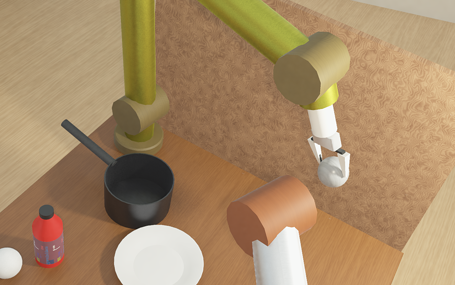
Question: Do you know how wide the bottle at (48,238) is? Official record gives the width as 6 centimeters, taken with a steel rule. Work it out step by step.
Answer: Real size ≈ 6.0 cm (your figure)
Answer: 6.0 cm
